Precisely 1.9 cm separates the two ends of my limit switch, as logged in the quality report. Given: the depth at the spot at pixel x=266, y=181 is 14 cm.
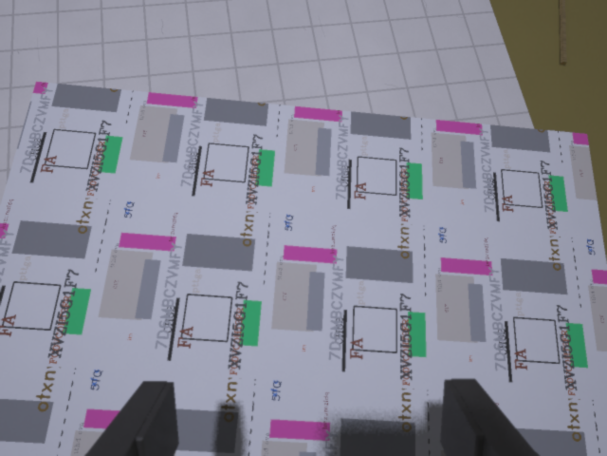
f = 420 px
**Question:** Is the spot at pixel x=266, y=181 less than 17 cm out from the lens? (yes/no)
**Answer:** yes

